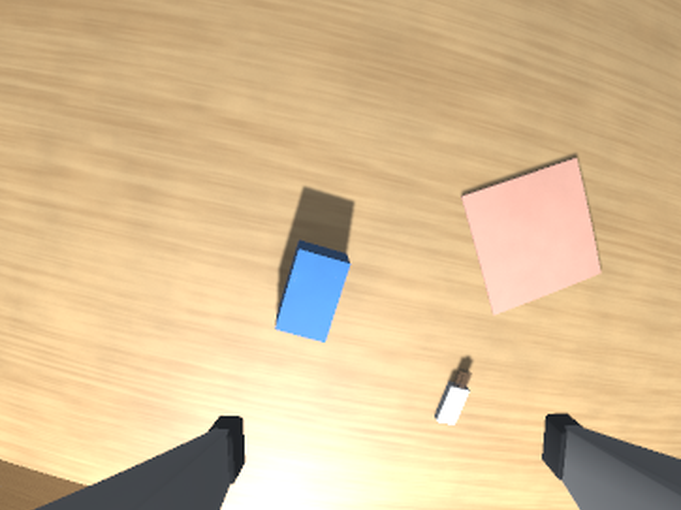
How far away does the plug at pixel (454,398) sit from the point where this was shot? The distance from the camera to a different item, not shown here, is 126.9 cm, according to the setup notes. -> It's about 47.7 cm away.
